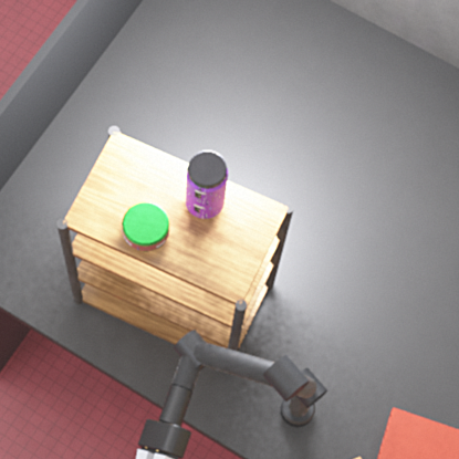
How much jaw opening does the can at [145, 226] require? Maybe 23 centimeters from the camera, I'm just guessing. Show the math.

Distance: about 205.3 cm
Edges: (122, 226), (169, 226)
Apparent size = 169 - 122 = 47 px
Focal length: about 1160 px
Physical size = distance * apparent size / focal length = 205.3 * 47 / 1160 = 8.3 cm
